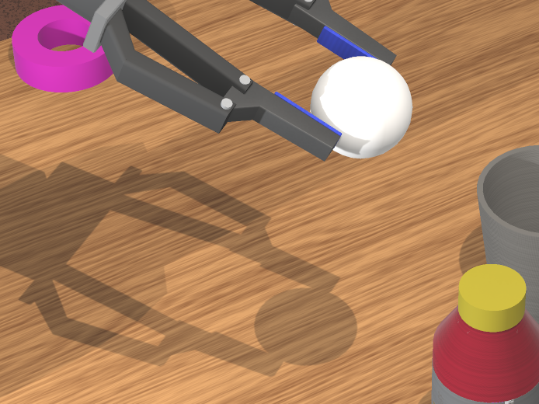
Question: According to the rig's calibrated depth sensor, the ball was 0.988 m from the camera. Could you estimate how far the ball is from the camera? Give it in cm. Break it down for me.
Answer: Distance = 98.8 cm (your figure)
Answer: 98.8 cm
